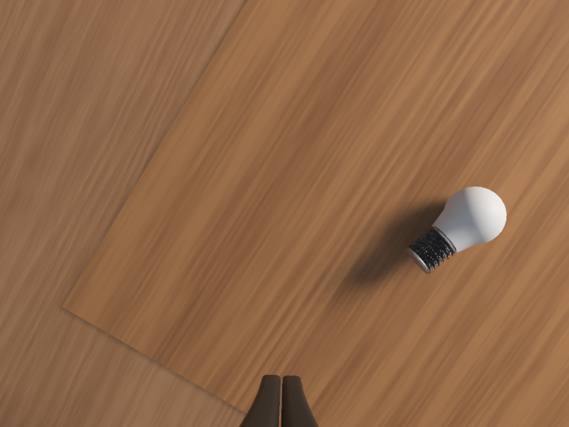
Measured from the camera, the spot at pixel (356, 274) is 22.2 cm away.
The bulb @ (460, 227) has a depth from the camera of 19.8 cm.
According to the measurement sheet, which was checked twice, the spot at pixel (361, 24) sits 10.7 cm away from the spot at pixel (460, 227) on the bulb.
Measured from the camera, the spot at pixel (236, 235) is 21.9 cm away.
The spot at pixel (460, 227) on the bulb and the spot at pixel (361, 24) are 10.7 cm apart.
